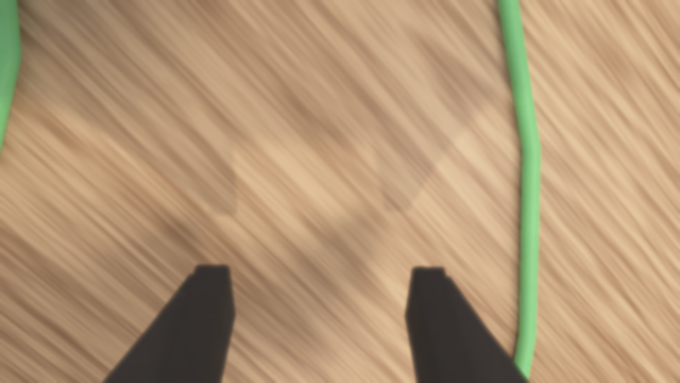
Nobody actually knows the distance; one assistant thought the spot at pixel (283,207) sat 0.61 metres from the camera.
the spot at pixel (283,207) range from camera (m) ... 0.096
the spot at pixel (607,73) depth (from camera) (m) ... 0.094
